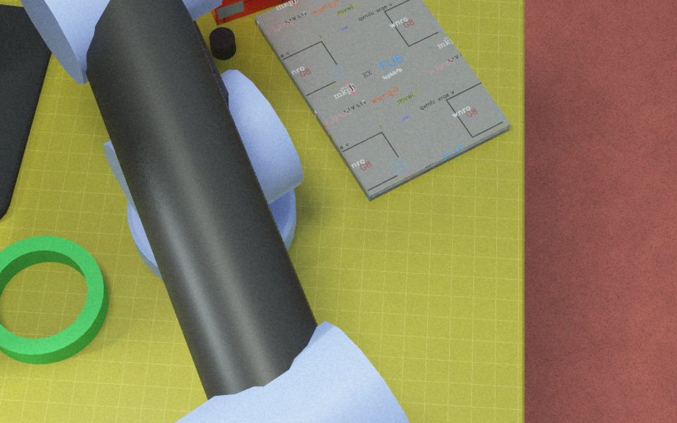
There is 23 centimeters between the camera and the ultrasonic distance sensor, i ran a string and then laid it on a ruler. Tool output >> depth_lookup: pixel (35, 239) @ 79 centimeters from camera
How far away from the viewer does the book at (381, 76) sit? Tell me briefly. The book at (381, 76) is at a depth of 85.5 centimeters.
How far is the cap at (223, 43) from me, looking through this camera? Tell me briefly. The cap at (223, 43) sits 85.8 centimeters from the camera.
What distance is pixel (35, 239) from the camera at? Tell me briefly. Pixel (35, 239) has a depth from the camera of 79 centimeters.
